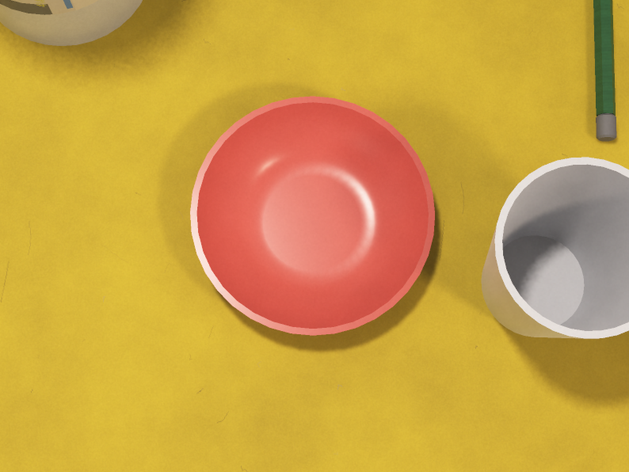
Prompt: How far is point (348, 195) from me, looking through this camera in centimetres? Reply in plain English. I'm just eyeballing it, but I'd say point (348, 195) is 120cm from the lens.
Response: Measured from the camera, point (348, 195) is 54.7cm away.

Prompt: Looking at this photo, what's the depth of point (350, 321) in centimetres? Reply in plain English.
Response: The depth of point (350, 321) is 51.5cm.

